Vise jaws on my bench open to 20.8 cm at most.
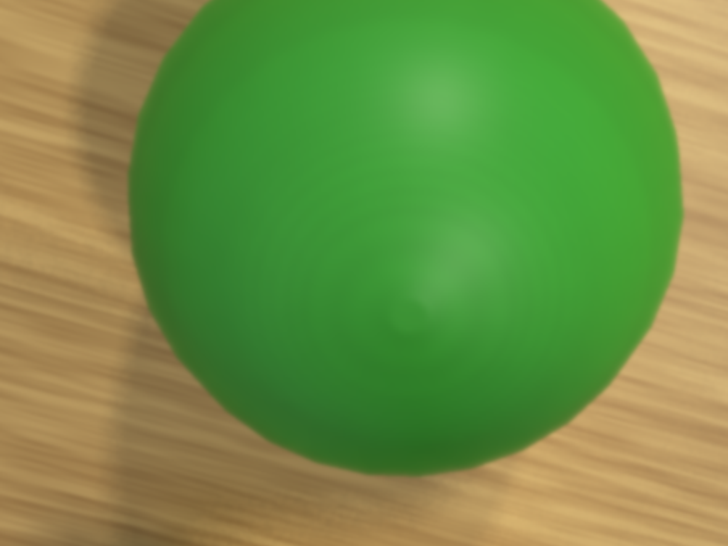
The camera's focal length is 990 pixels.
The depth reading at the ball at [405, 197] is 9 cm.
